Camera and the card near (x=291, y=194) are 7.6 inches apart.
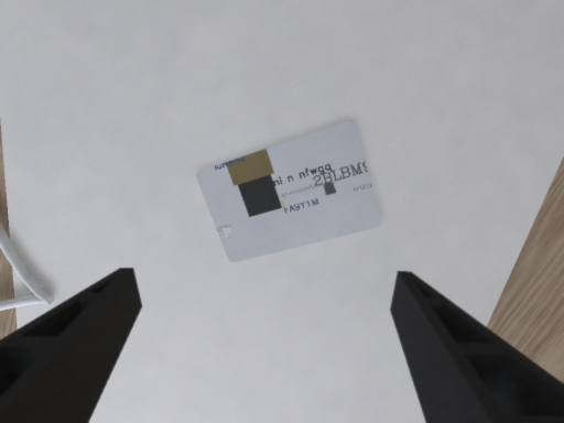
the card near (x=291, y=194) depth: 7.6 inches.
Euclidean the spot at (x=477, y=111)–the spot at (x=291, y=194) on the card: 4 inches.
